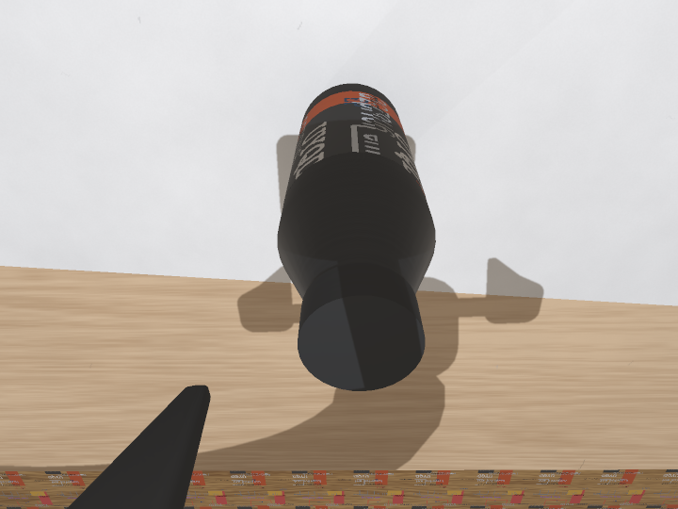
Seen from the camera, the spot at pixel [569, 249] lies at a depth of 279 mm.
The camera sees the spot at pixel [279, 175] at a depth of 256 mm.
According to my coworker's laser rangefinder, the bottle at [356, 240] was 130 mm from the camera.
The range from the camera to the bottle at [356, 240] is 130 mm.
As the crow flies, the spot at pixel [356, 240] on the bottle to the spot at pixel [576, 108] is 173 mm.
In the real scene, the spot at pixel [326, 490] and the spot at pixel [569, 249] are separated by 1713 mm, point to point.
